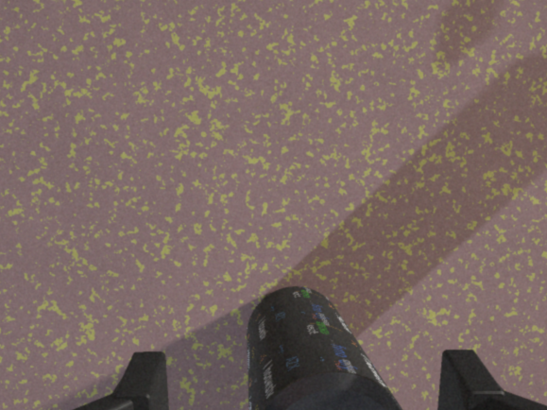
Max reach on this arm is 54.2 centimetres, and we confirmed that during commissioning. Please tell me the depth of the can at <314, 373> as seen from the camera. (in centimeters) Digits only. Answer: 17.6
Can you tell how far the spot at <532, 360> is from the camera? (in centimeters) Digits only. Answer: 31.6
